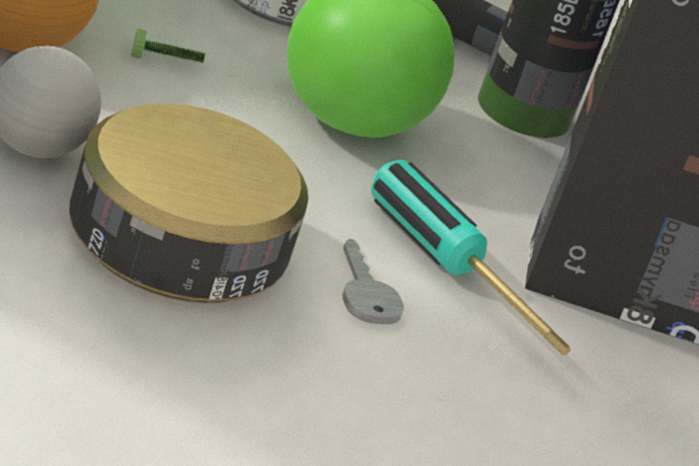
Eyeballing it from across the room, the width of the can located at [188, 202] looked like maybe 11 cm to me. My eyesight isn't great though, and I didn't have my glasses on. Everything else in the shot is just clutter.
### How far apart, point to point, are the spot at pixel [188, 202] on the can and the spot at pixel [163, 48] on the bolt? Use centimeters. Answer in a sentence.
In the real scene, the spot at pixel [188, 202] on the can and the spot at pixel [163, 48] on the bolt are separated by 15.5 cm, point to point.

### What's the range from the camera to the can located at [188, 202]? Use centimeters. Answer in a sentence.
The can located at [188, 202] is at a depth of 87 cm.

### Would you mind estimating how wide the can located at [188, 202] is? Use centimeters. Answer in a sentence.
Edge to edge, the can located at [188, 202] spans 8.3 cm.

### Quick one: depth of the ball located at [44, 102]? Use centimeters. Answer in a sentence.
The camera sees the ball located at [44, 102] at a depth of 90.7 cm.

